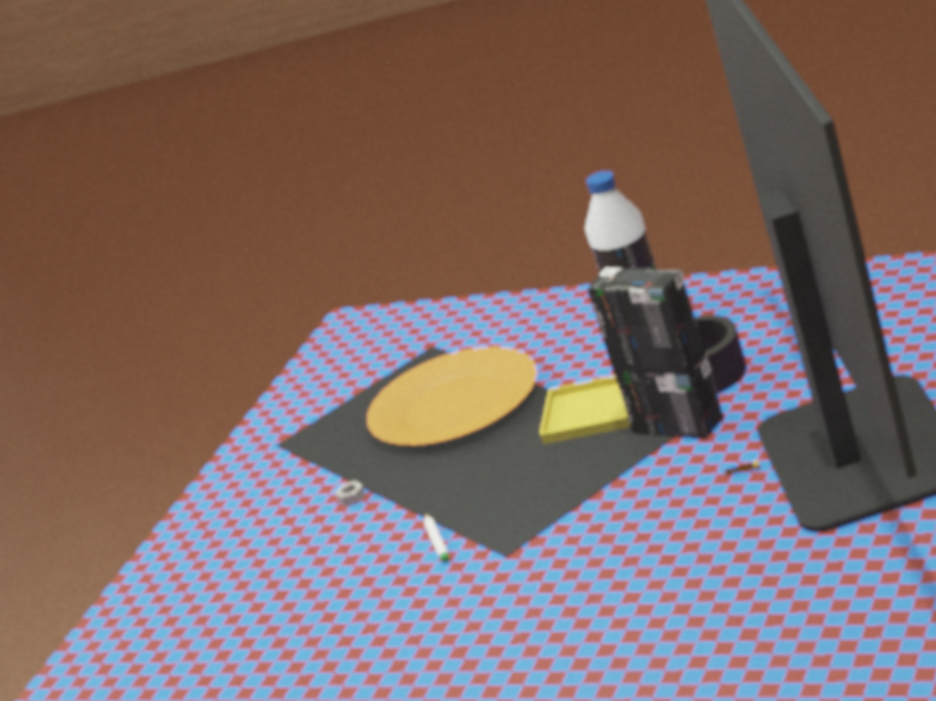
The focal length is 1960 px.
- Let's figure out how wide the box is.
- roughly 0.1 m
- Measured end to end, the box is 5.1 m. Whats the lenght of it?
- 5.1 m can't be right. It looks like about 0.18 m.
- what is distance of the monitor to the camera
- Close to 1.77 m.
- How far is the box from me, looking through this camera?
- That's 1.96 m.
